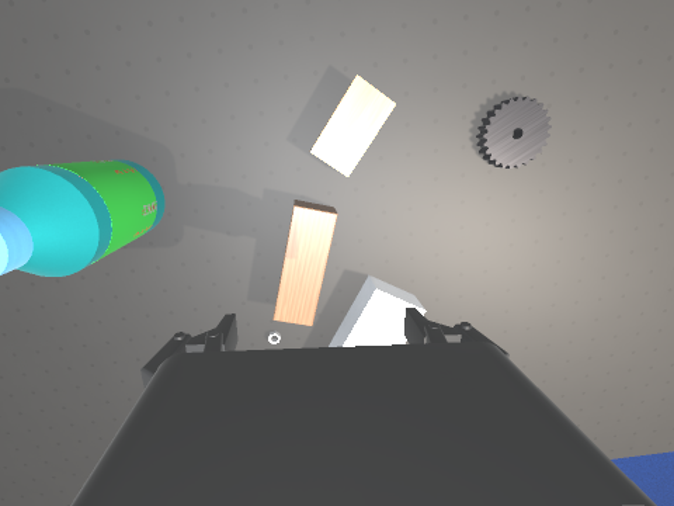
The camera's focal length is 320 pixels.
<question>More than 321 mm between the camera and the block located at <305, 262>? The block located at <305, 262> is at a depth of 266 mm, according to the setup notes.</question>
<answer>no</answer>
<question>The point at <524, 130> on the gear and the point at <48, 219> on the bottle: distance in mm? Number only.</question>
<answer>328</answer>
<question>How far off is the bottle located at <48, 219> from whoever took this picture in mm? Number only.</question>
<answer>156</answer>
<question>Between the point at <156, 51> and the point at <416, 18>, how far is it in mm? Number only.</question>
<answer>196</answer>
